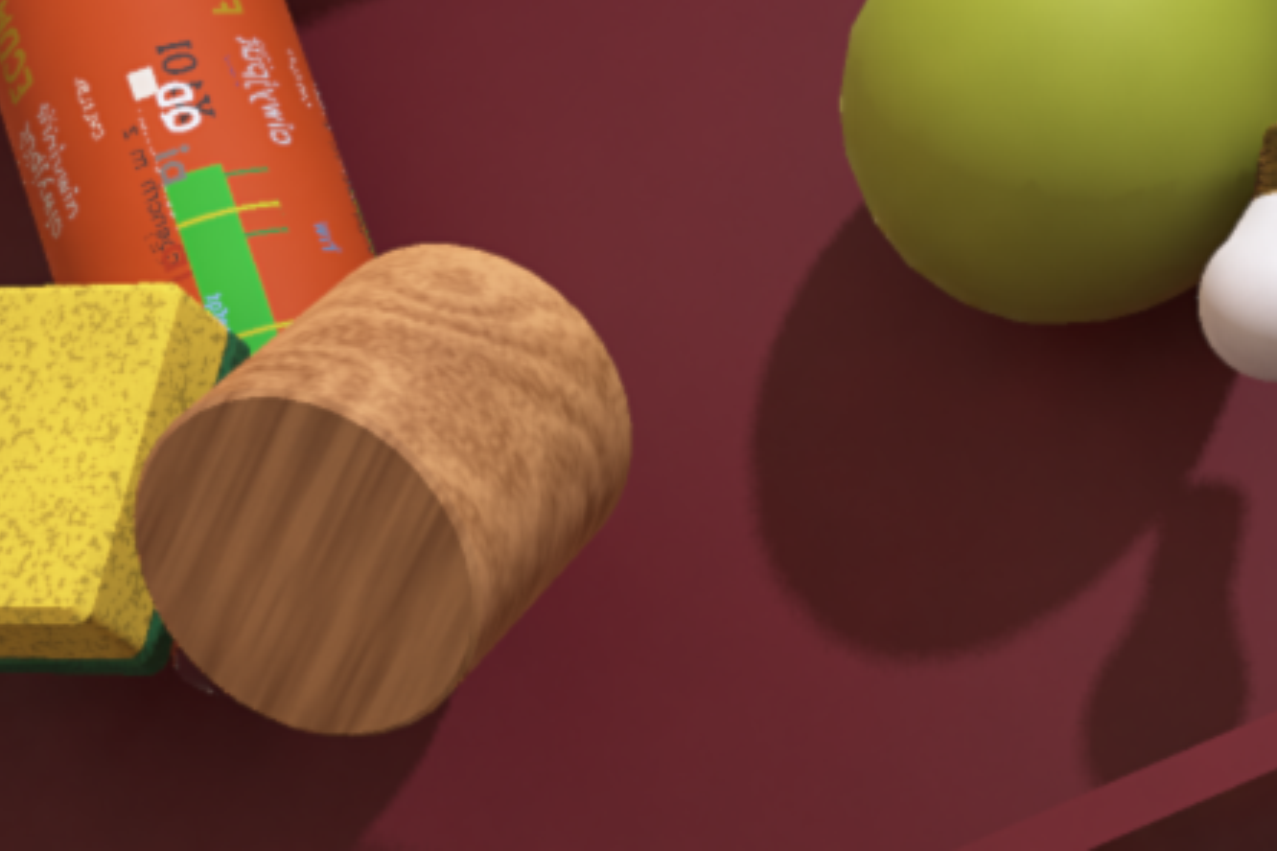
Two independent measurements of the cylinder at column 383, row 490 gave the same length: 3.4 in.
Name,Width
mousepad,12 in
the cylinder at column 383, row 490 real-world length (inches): 3.4
